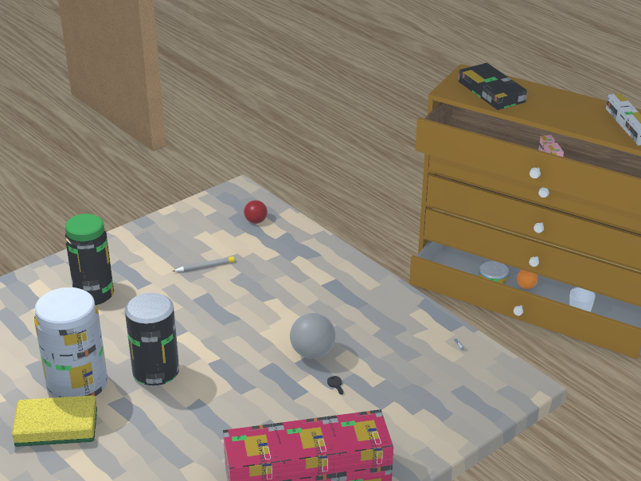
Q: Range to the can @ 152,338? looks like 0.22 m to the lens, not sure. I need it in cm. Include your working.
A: Actual size ≈ 6.5 cm
Edge pixels: (128, 341), (176, 337)
Apparent size = √((176 - 128)² + (341 - 337)²) = 48 px
Focal length ≈ 1170 px
Distance from the camera = focal length · actual size / apparent size = 1170 · 6.5 / 48 = 158.4 cm
